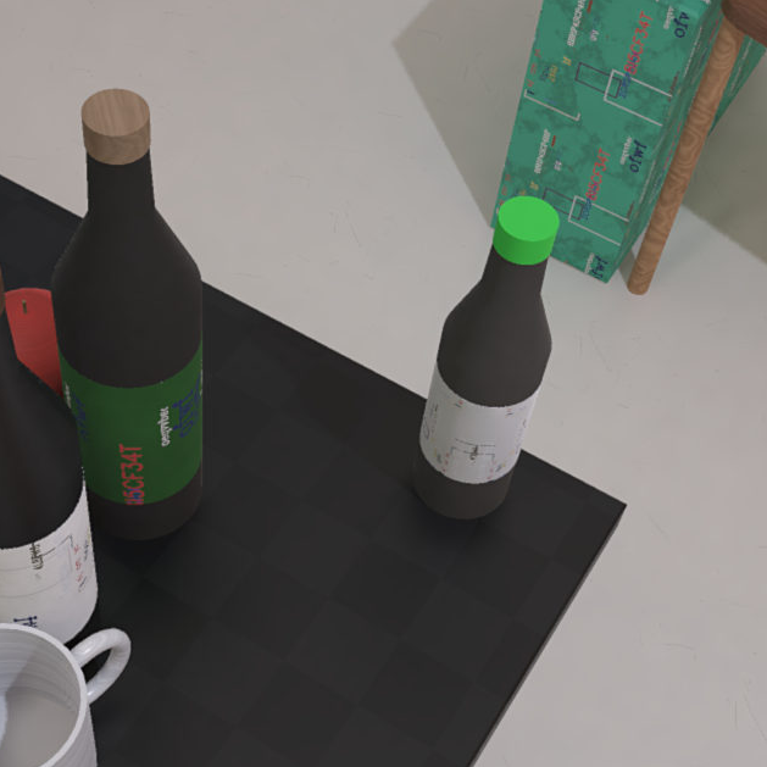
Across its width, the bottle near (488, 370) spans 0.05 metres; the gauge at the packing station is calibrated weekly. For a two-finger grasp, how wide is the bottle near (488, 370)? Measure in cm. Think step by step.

Actual size = 5.0 cm, as given
There's nothing to calculate: the width is 5.0 cm.
